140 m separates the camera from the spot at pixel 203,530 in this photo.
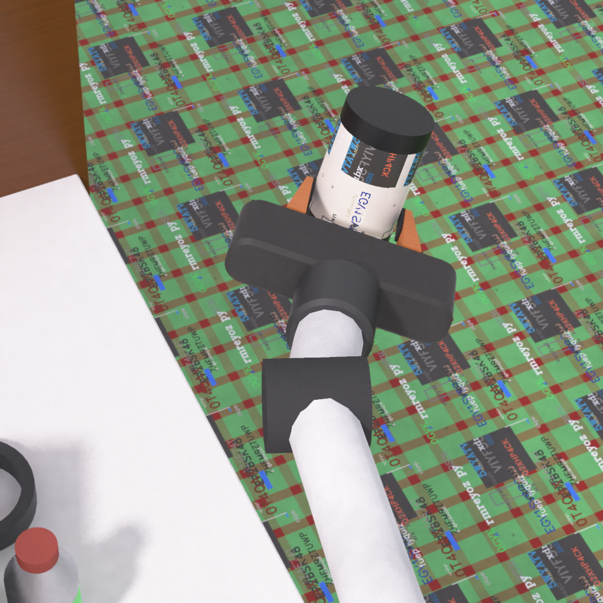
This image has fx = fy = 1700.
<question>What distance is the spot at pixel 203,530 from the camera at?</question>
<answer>It looks closer to 136.5 cm, so I'd double-check that 140 m.</answer>
